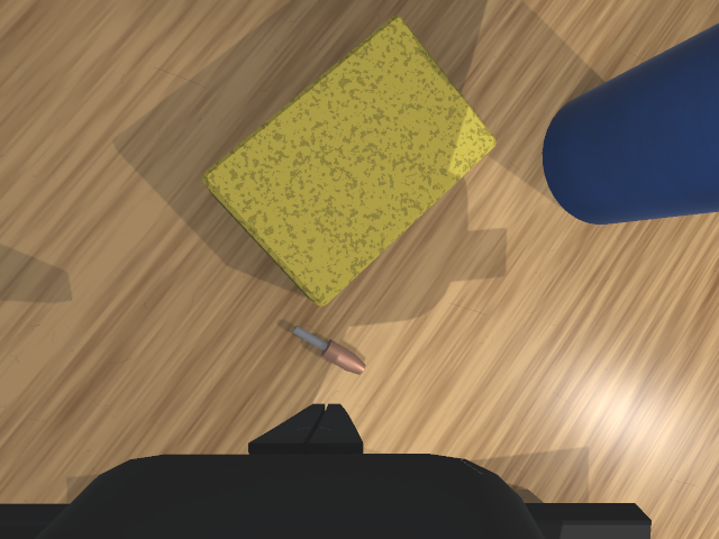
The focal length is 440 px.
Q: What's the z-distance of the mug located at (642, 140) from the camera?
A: approximately 179 mm
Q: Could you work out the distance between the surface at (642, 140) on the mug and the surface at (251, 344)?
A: approximately 190 mm
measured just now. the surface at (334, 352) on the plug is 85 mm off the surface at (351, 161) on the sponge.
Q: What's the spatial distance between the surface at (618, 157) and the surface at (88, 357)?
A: approximately 240 mm
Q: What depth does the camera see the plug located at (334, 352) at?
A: approximately 201 mm
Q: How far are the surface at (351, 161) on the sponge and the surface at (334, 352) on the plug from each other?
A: 85 mm
